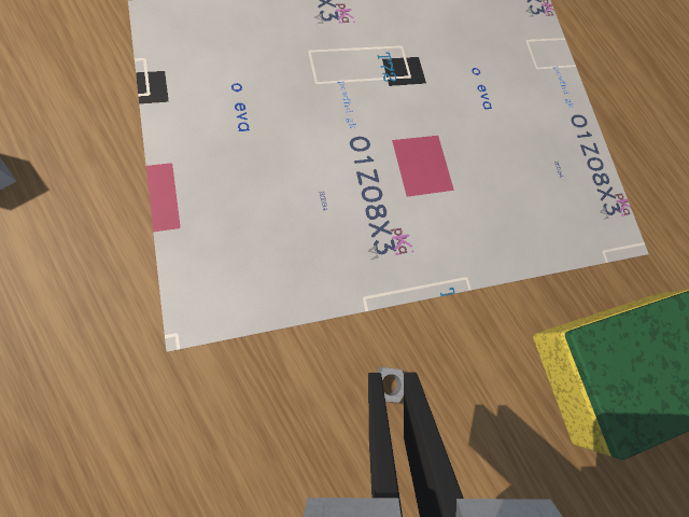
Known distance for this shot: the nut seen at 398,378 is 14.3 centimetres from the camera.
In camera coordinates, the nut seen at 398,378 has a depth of 14.3 centimetres.
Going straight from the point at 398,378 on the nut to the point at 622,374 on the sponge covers 8.2 centimetres.
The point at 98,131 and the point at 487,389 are 18.8 centimetres apart.
